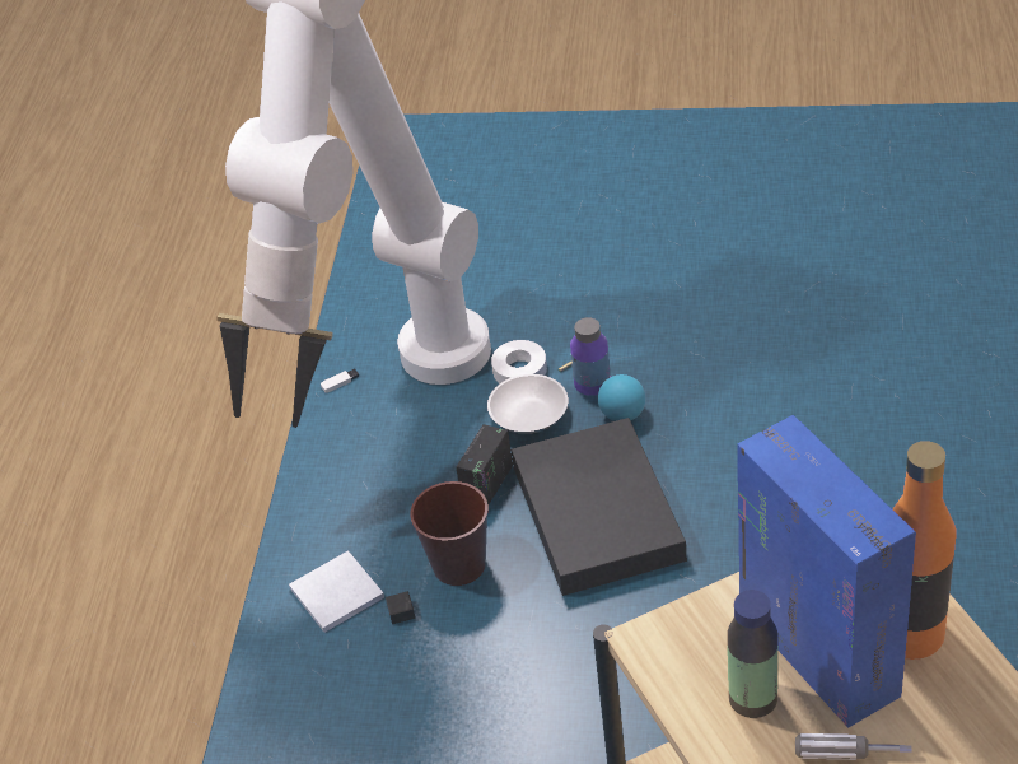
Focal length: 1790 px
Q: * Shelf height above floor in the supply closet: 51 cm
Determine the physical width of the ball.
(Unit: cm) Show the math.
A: Distance from the camera: about 210.4 cm
Opposite edges: (598, 397), (644, 397)
Apparent span = 644 - 598 = 46 px
Actual span = distance from the camera * apparent span / focal length = 210.4 * 46 / 1790 = 5.4 cm
